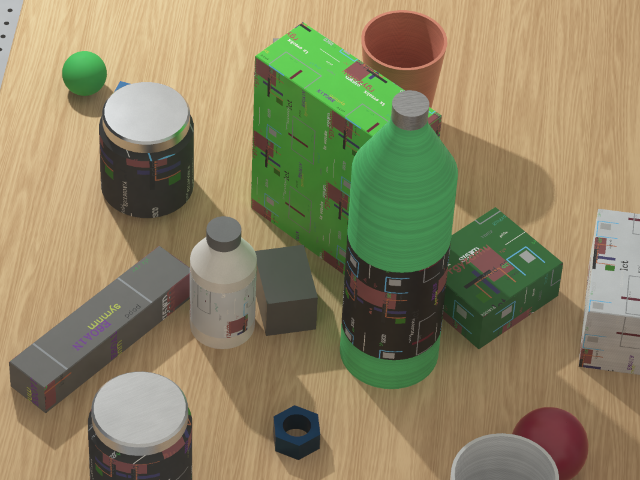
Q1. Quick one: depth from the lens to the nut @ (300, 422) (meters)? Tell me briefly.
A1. Close to 2.37 m.

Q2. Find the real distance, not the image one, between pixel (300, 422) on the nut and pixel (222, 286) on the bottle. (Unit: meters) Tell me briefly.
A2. Straight line: 0.13 m.

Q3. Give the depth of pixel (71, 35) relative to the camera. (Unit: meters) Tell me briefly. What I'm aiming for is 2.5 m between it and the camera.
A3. Approximately 2.69 m.

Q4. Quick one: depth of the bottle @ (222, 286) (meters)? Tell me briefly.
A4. Maybe 2.37 m.

